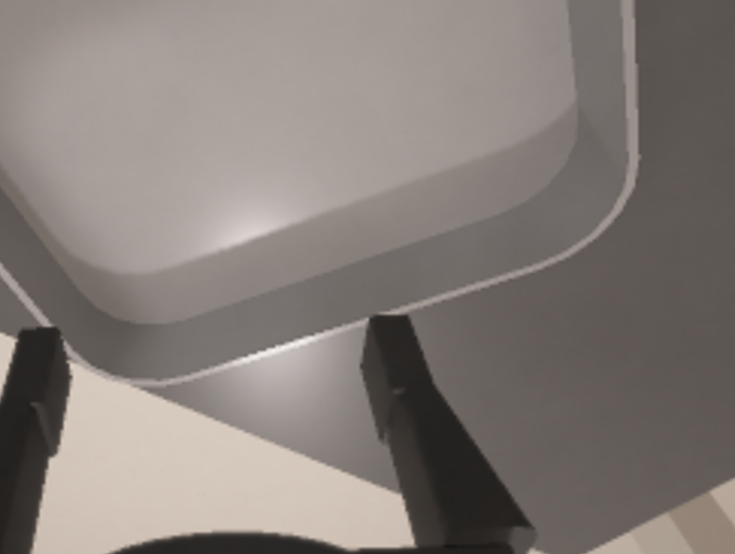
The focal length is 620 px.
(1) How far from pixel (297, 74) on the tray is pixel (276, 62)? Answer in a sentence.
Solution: From pixel (297, 74) on the tray to pixel (276, 62) it is 1 centimetre.
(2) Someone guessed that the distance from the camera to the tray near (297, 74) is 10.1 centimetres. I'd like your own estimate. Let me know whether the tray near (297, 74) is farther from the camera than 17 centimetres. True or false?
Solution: true
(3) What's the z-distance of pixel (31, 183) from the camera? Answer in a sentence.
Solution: In camera coordinates, pixel (31, 183) has a depth of 22 centimetres.
